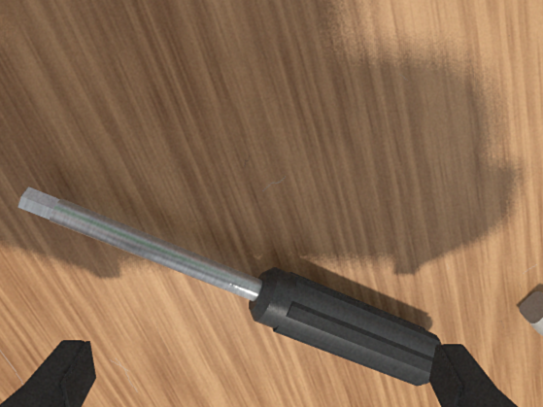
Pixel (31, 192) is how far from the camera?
Close to 12.9cm.

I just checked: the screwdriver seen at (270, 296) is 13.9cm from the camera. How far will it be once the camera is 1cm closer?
That comes to 12.9cm.

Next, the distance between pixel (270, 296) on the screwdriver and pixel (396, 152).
It comes to 6.5cm.

